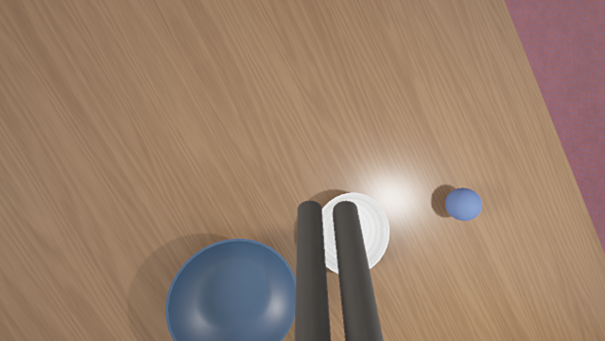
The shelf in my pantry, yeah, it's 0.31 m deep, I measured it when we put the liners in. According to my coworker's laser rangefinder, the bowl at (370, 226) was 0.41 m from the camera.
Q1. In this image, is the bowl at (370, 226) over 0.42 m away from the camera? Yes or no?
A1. no

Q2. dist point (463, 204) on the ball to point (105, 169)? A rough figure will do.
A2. 0.43 m

